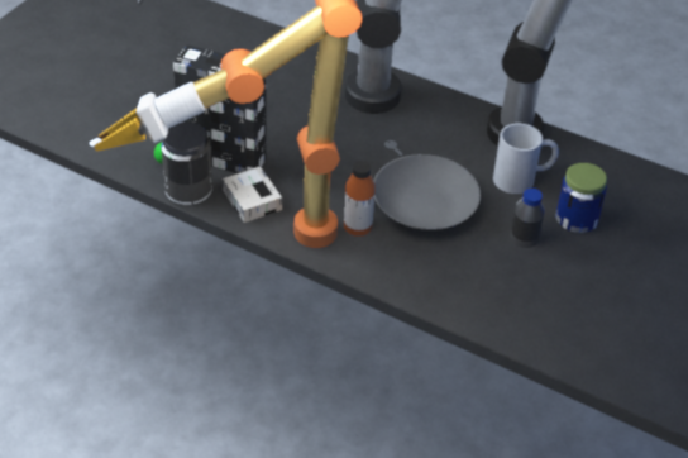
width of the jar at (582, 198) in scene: 0.07 metres
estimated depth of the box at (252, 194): 2.06 metres
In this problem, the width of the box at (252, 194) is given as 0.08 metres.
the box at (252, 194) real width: 0.08 metres
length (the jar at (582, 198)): 0.12 metres
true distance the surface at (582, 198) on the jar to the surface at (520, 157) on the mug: 0.13 metres
